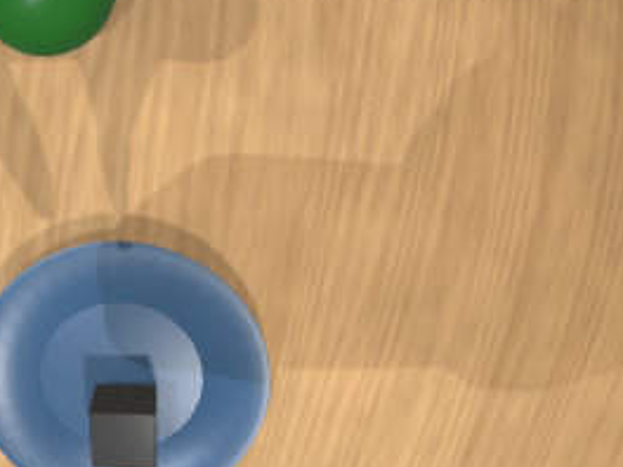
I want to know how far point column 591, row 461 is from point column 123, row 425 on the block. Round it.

The vector from point column 123, row 425 on the block to point column 591, row 461 has a length of 13 inches.

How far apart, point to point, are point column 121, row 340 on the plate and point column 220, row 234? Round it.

The Euclidean distance from point column 121, row 340 on the plate to point column 220, row 234 measures 3 inches.

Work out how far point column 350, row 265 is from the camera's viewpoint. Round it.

In camera coordinates, point column 350, row 265 has a depth of 11 inches.

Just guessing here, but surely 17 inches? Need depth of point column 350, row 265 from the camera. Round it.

Measured from the camera, point column 350, row 265 is 11 inches away.

